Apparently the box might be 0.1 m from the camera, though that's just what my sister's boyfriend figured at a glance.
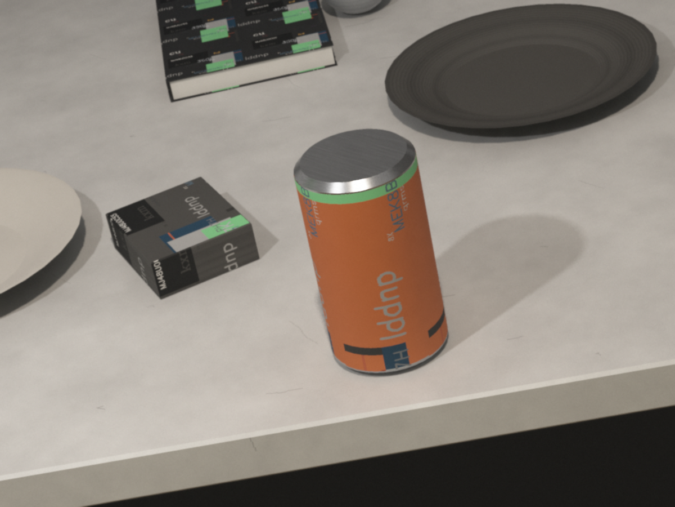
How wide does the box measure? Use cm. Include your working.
Distance: about 117.9 cm
Edges: (125, 259), (240, 213)
Apparent size = sqrt((240 - 125)^2 + (259 - 213)^2) = 124 px
Focal length: about 1890 px
Physical size = distance * apparent size / focal length = 117.9 * 124 / 1890 = 7.7 cm
